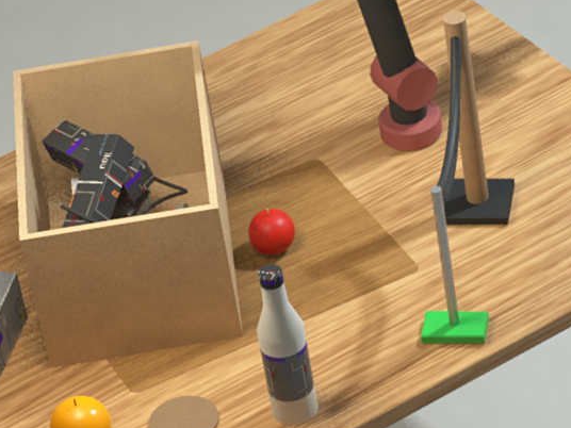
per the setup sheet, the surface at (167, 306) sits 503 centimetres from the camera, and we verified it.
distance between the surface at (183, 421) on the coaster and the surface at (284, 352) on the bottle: 22 centimetres
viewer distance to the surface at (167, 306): 503 centimetres
